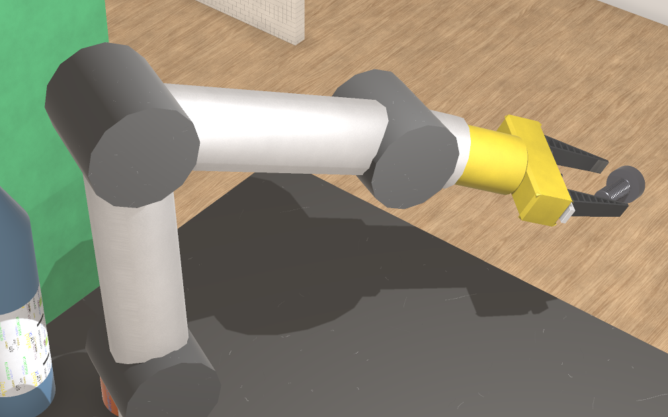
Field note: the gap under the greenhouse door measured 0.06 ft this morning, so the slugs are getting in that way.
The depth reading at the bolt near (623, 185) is 5.2 ft.
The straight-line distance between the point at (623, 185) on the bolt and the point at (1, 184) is 2.8 ft.
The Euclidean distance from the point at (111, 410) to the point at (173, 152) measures 1.5 ft.
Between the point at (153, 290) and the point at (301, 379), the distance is 1.2 ft.
